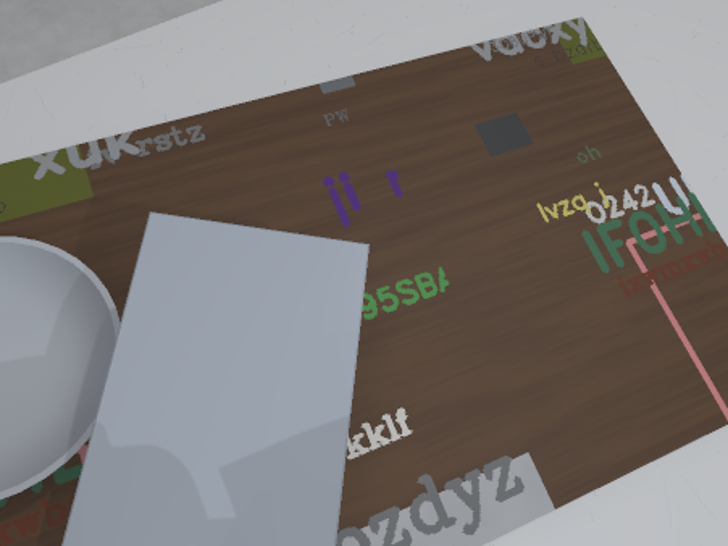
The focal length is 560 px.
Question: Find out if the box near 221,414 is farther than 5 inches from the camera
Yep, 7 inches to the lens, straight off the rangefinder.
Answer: yes

